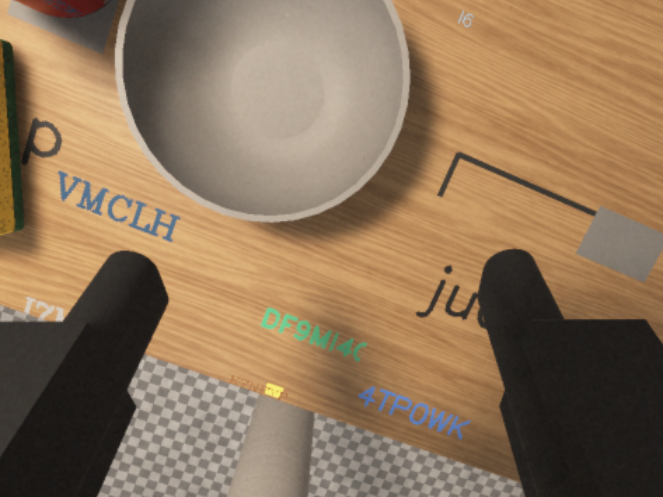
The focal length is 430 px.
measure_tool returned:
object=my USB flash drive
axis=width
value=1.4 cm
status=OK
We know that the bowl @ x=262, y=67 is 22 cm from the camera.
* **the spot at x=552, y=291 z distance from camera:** 25 cm
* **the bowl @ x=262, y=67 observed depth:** 22 cm
